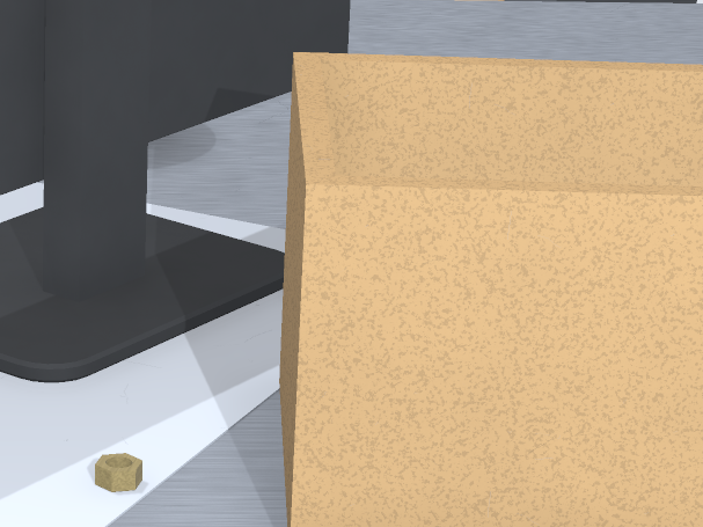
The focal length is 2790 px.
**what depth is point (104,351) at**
About 1.387 meters.

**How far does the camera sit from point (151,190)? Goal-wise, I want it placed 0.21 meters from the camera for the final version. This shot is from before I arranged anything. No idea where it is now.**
About 1.661 meters.

